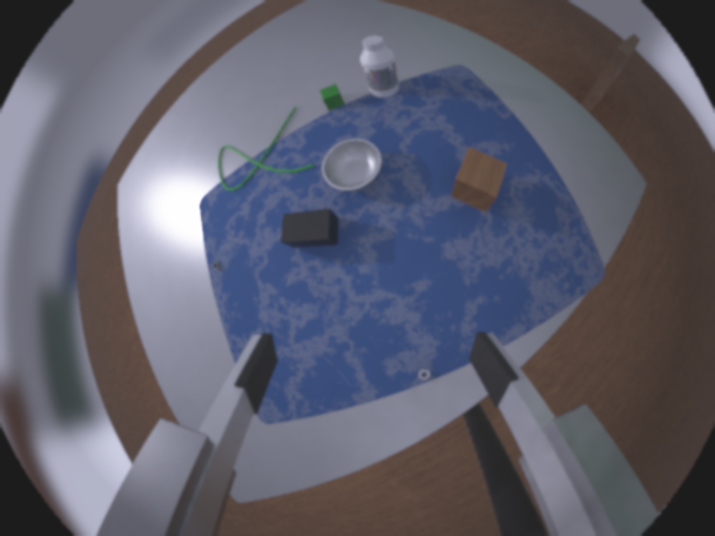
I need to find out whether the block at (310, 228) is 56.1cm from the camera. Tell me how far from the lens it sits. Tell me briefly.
Close to 29.8cm.

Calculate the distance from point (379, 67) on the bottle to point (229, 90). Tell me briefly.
That's roughly 44.7cm.

